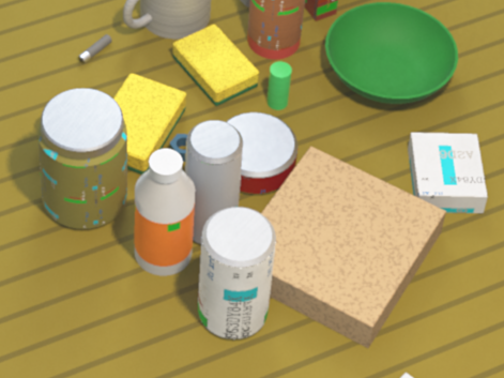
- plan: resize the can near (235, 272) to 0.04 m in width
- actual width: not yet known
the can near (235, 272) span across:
0.06 m
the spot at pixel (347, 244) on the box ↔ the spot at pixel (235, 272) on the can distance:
0.16 m
